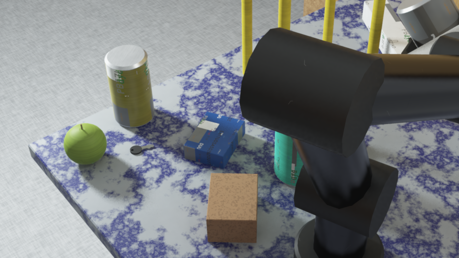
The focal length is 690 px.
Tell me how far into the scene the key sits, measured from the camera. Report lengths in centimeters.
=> Estimated at 108.2 centimetres.
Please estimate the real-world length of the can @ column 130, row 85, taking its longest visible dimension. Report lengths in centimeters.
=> Approximately 13.3 centimetres.
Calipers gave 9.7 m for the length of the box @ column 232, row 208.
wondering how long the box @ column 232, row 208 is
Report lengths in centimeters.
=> About 9.7 centimetres, going by the photo. Is 9.7 m a typo?
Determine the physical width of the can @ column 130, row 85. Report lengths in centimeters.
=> I'd estimate 6.4 centimetres.
